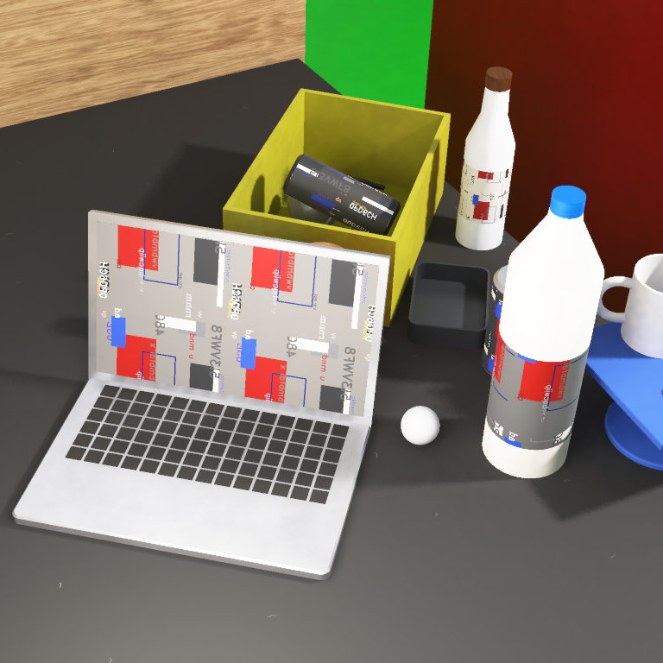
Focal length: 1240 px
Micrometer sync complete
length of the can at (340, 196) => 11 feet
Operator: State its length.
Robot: It looks closer to 0.4 feet, so I'd double-check that 11 feet.
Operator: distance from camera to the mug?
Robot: Roughly 4 feet.
